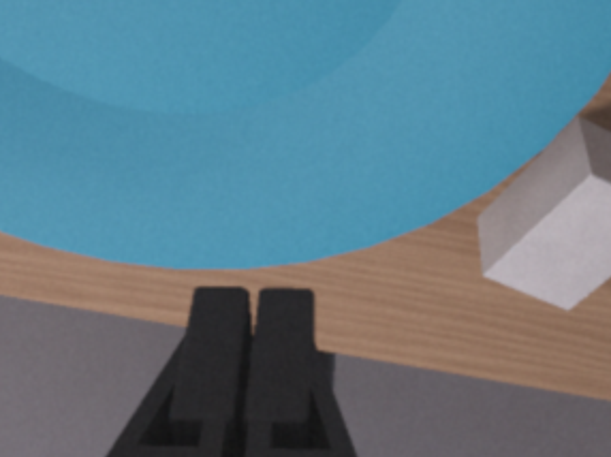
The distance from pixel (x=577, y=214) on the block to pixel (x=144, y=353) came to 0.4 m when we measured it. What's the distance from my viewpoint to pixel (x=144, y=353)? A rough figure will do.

About 0.53 m.

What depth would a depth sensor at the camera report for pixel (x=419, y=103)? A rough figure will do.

About 0.17 m.

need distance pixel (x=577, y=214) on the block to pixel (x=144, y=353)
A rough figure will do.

0.4 m.

